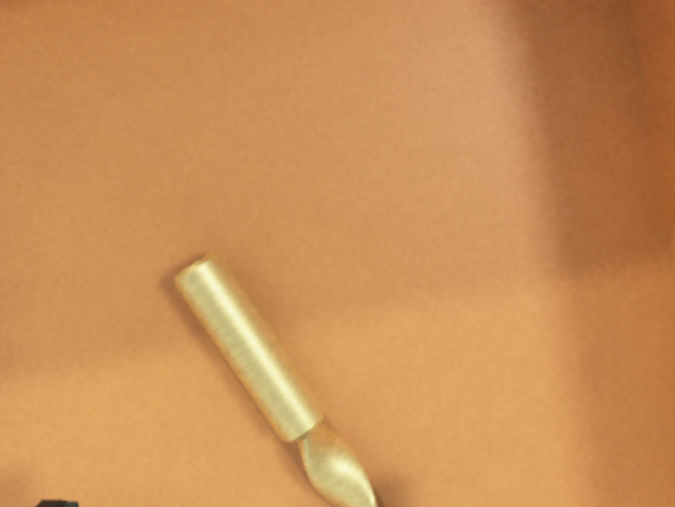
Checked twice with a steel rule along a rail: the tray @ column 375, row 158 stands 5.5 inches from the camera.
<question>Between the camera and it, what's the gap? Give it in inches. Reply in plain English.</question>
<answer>The distance from the camera to the tray @ column 375, row 158 is 5.5 inches.</answer>
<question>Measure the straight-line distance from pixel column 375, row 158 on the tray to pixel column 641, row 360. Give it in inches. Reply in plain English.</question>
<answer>Measured in 3D, the distance from pixel column 375, row 158 on the tray to pixel column 641, row 360 is 3 inches.</answer>
